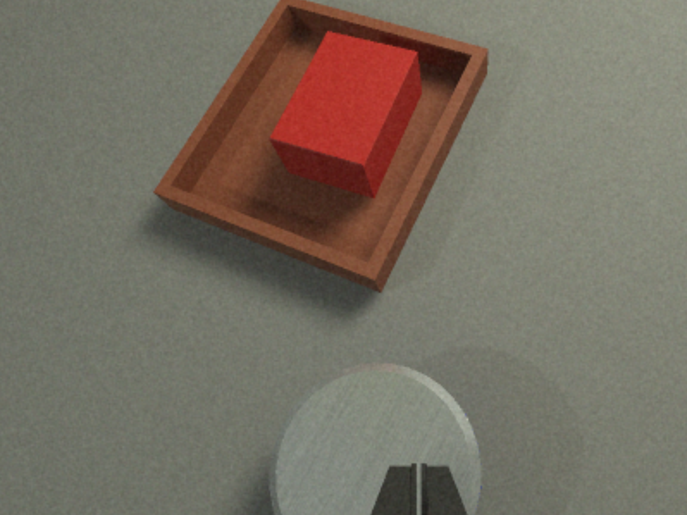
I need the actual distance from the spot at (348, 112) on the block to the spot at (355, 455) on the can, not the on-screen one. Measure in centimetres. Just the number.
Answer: 16.3
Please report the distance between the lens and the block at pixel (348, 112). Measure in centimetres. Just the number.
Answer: 26.5
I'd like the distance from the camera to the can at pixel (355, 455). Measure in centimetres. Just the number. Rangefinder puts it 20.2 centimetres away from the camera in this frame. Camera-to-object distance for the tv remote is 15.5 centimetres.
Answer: 20.2
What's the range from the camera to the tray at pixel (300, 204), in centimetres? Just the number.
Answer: 29
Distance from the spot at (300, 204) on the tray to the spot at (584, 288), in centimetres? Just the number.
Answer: 15.5
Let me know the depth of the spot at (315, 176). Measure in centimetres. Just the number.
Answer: 28.8
